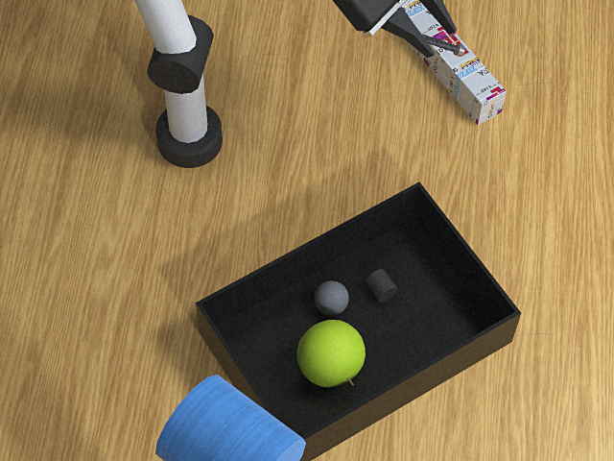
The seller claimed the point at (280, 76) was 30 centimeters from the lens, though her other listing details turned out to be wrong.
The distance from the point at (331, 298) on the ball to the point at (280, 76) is 34.6 centimeters.
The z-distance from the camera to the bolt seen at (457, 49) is 150.4 centimeters.
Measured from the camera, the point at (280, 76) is 182.3 centimeters away.
